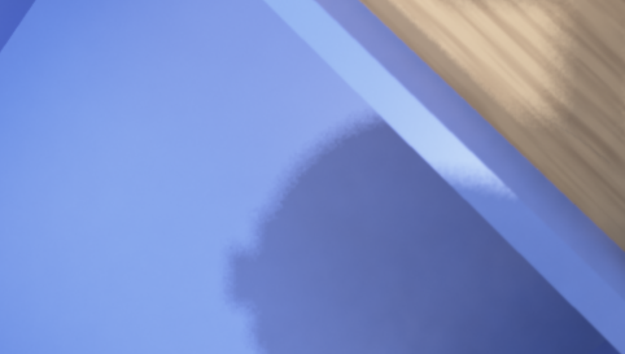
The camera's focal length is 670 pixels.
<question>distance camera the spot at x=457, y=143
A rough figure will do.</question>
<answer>4 in</answer>
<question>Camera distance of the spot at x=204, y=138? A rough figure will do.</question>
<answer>7 in</answer>
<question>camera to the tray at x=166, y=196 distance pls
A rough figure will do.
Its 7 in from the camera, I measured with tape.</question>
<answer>7 in</answer>
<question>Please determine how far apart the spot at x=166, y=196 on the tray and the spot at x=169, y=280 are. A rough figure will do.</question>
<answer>1 in</answer>
